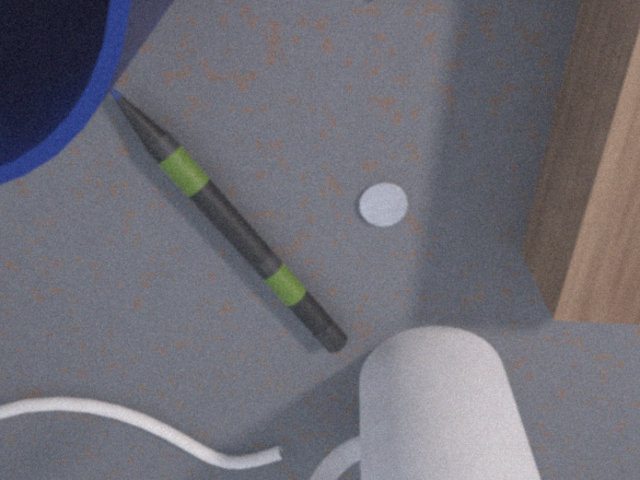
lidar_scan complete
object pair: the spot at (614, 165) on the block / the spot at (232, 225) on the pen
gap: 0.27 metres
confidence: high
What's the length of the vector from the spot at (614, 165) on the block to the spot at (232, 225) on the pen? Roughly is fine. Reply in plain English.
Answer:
Between the spot at (614, 165) on the block and the spot at (232, 225) on the pen, the distance is 0.27 metres.
